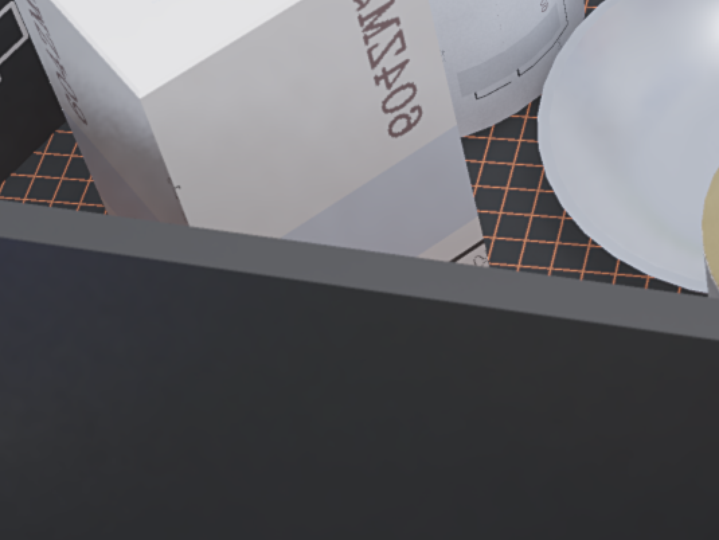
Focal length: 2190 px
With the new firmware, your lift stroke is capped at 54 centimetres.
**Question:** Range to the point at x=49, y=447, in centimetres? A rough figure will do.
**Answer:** ~41 centimetres.

